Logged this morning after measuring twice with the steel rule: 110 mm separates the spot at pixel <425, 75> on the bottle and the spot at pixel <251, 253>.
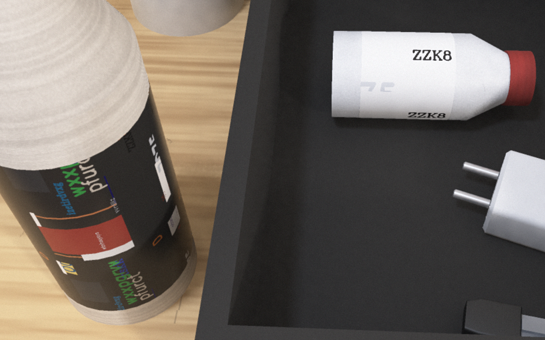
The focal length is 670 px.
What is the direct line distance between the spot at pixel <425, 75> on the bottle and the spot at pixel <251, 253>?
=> 110 mm
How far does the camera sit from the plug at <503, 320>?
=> 236 mm
